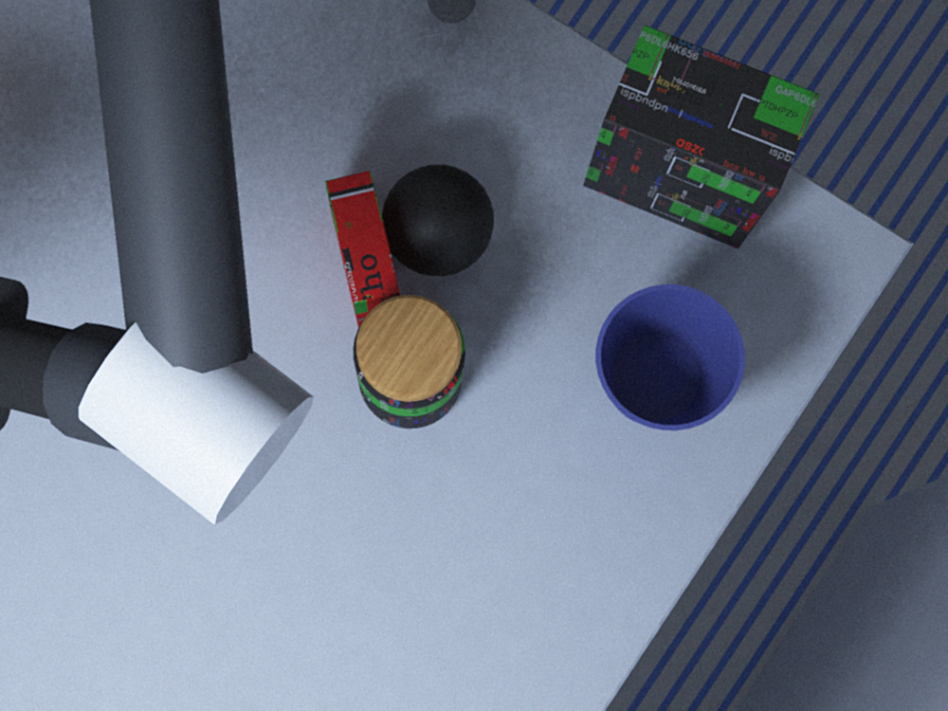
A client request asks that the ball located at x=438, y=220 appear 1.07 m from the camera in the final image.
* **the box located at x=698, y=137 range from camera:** 1.12 m
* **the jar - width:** 0.06 m
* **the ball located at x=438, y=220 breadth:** 0.06 m
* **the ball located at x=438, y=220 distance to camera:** 1.21 m
